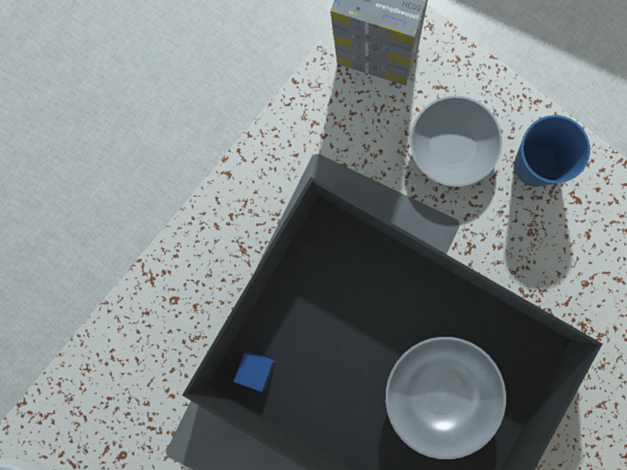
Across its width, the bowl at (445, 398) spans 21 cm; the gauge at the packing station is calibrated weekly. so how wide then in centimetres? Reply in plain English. The answer is 21 centimeters.
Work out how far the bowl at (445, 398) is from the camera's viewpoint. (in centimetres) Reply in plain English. It's 137.9 centimeters away.
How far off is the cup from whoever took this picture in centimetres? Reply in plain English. That's 141.9 centimeters.
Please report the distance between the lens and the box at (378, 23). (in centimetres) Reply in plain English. 118.3 centimeters.
